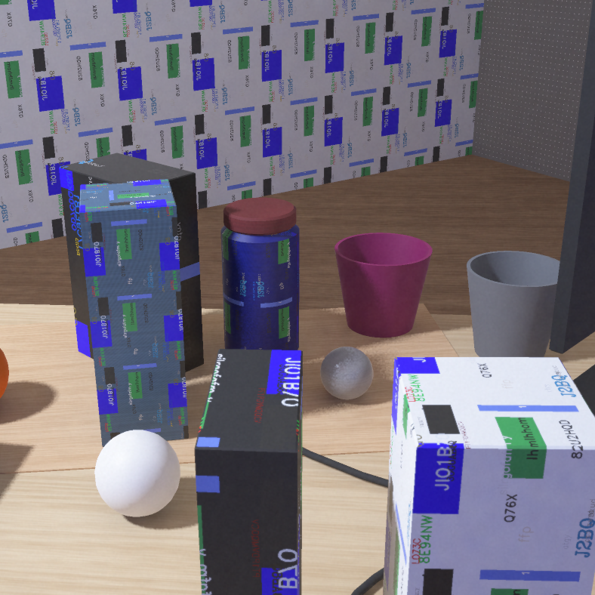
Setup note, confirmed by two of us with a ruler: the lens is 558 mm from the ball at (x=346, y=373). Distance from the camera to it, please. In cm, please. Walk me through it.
Distance ≈ 55.8 cm, as given
Answer: 55.8 cm
